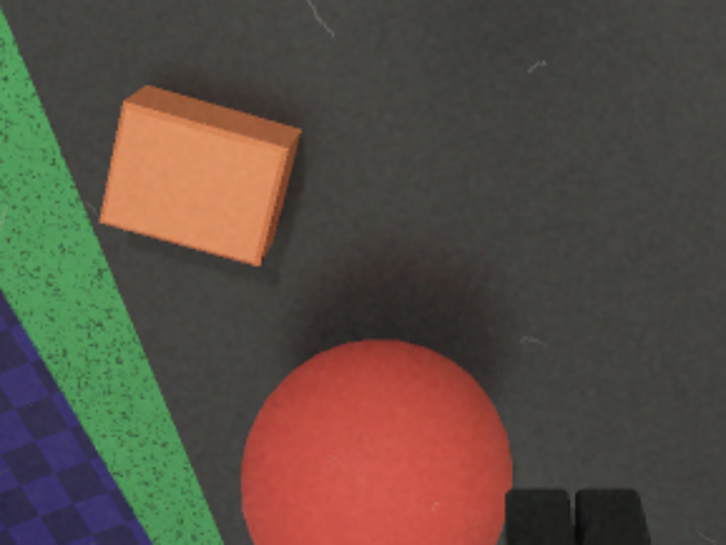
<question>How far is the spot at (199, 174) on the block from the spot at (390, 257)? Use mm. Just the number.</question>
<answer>56</answer>
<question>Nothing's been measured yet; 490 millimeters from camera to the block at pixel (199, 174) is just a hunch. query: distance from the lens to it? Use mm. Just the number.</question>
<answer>249</answer>
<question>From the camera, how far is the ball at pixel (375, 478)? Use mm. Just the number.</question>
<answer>228</answer>
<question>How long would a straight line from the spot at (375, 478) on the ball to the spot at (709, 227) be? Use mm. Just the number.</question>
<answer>109</answer>
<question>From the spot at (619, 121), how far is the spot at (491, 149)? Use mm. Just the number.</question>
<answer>33</answer>
